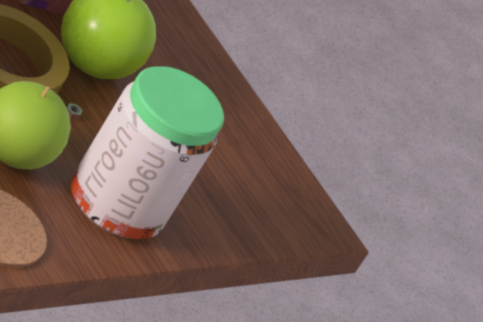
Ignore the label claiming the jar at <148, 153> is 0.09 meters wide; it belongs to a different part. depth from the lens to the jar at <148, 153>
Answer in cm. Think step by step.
Physical span ≈ 8.6 cm
Edges: (103, 124), (192, 181)
Span in the image = √((192 − 103)² + (181 − 124)²) = 106 px
Focal length ≈ 3730 px
Distance = focal length × physical span ÷ span in the image = 3730 × 8.6 ÷ 106 = 302.6 cm
